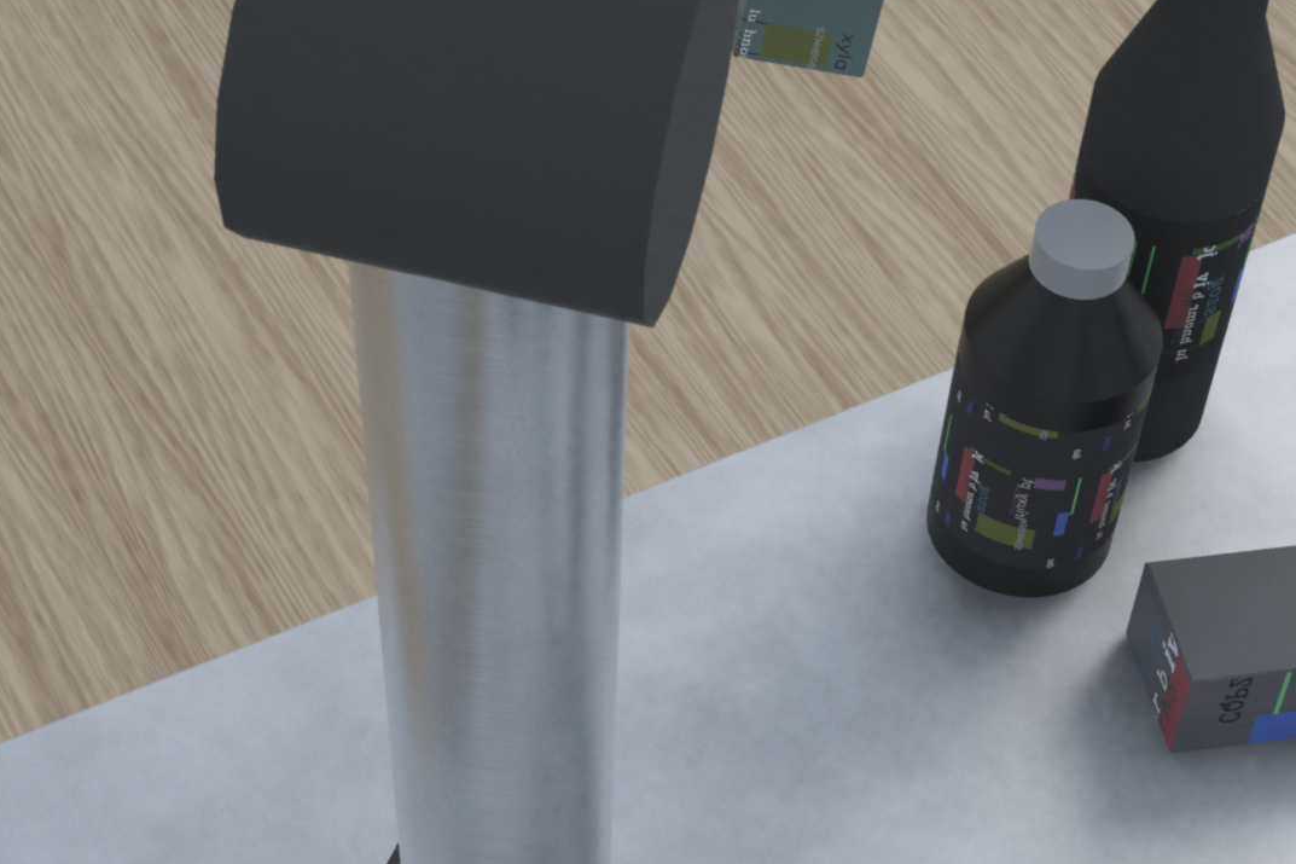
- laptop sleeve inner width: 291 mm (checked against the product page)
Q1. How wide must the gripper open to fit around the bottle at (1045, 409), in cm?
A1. 6 cm

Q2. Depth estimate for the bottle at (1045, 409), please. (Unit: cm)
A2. 102.2 cm

